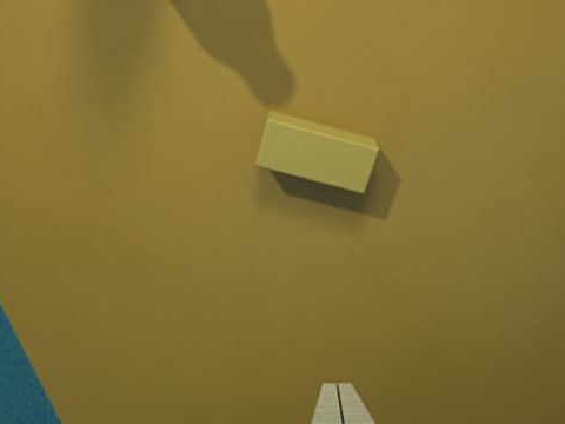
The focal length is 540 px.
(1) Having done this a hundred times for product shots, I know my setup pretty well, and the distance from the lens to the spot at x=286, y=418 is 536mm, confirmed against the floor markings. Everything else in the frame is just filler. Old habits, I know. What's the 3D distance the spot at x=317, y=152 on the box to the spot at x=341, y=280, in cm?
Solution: around 13.3 cm
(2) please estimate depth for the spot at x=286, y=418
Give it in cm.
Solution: 53.6 cm
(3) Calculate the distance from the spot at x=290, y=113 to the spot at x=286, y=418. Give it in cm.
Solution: around 30.5 cm
